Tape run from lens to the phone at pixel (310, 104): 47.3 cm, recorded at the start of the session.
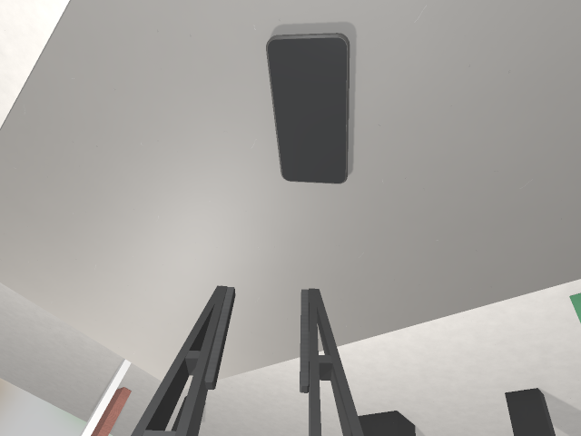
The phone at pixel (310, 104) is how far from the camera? 47.3 cm
